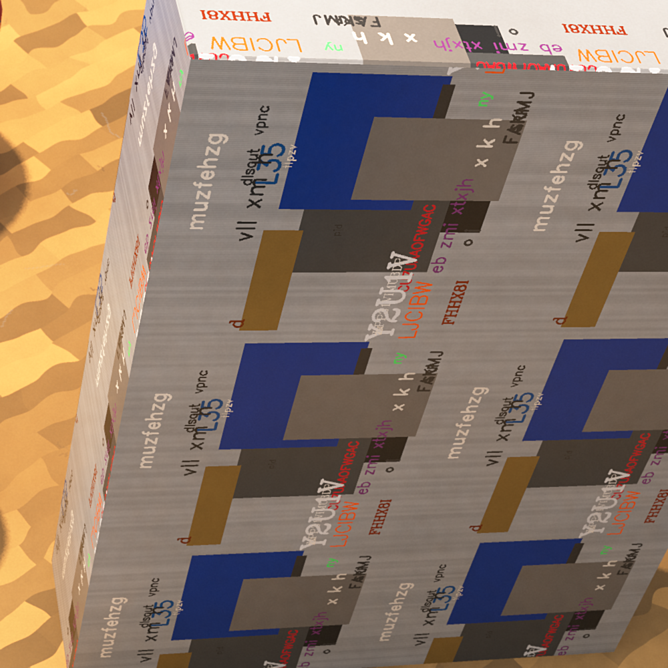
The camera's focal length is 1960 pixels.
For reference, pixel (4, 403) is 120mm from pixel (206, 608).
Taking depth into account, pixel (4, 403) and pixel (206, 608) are 120mm apart.
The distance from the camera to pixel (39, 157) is 704mm.
